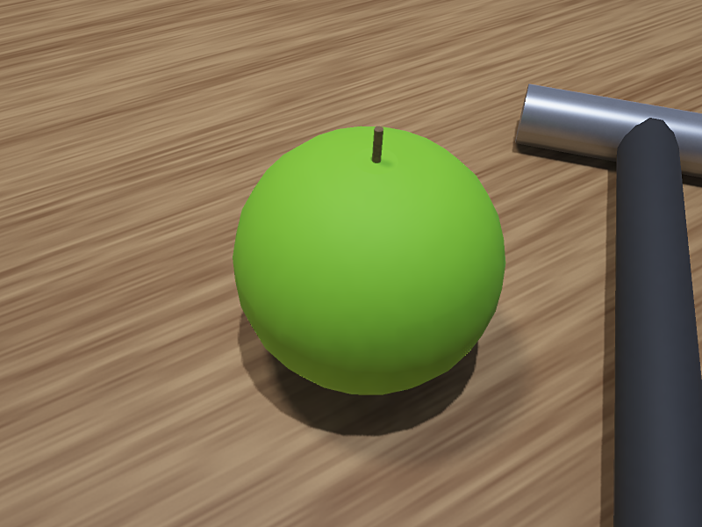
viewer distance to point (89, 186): 294mm
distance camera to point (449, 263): 181mm
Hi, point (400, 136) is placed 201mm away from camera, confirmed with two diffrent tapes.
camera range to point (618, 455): 198mm
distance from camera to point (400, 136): 201mm
